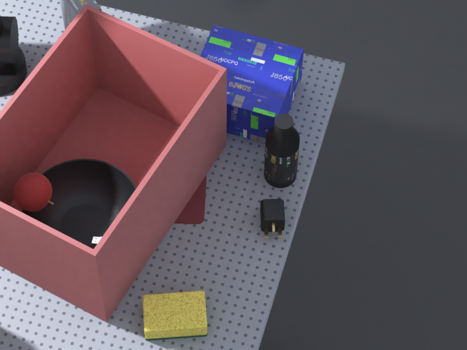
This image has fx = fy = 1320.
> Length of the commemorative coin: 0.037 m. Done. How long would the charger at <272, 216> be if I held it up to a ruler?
around 0.06 m
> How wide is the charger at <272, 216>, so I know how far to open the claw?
around 0.04 m
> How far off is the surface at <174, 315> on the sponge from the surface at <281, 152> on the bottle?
around 0.31 m
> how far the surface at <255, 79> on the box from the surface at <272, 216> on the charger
around 0.24 m
